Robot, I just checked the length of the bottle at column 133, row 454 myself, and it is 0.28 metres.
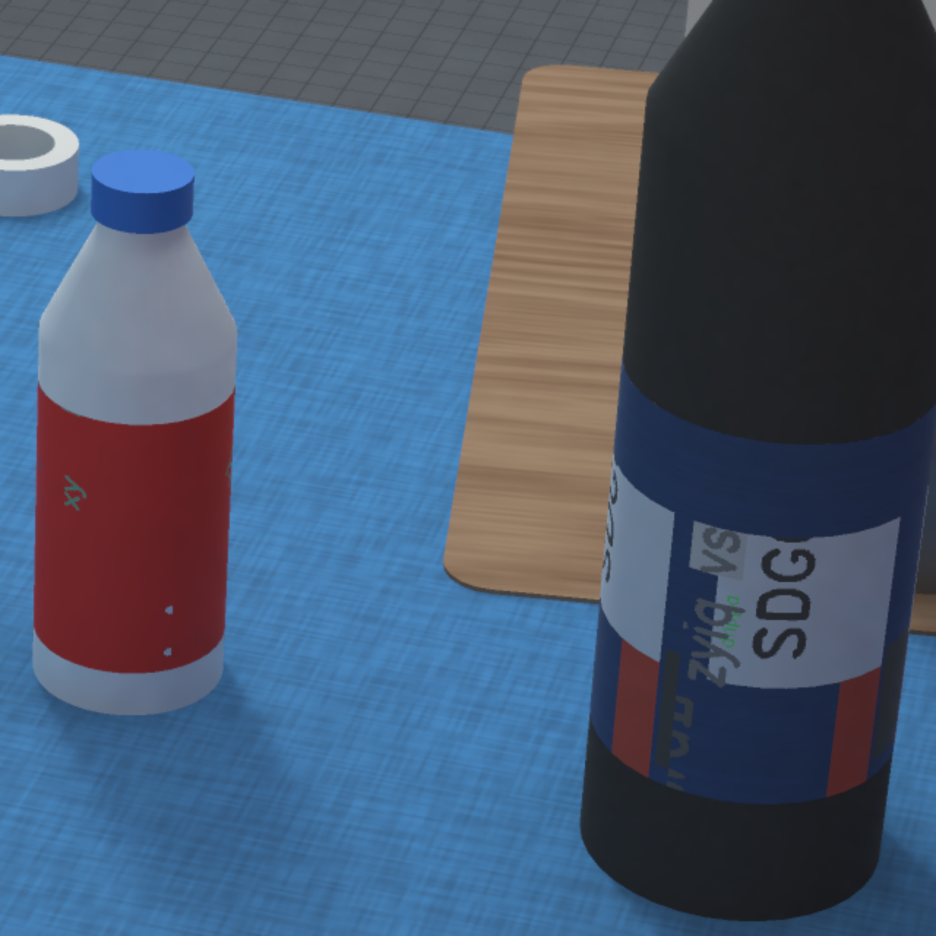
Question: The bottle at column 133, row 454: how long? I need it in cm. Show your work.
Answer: Actual span ≈ 28.0 cm, as given
No estimate is needed, so the answer is 28.0 cm.
